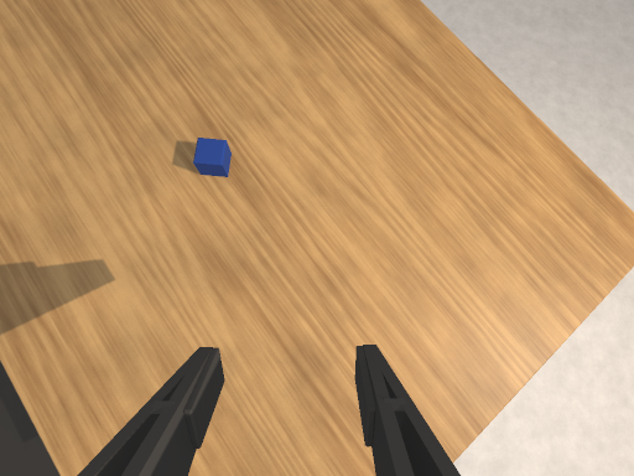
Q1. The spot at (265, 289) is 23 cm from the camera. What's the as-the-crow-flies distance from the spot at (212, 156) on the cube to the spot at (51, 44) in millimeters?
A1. I get 209 millimeters.

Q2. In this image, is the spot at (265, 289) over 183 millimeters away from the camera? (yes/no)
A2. Yes.

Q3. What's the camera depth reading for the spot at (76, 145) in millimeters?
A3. 247 millimeters from the camera.

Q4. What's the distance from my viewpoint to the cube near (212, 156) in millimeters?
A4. It's 230 millimeters away.

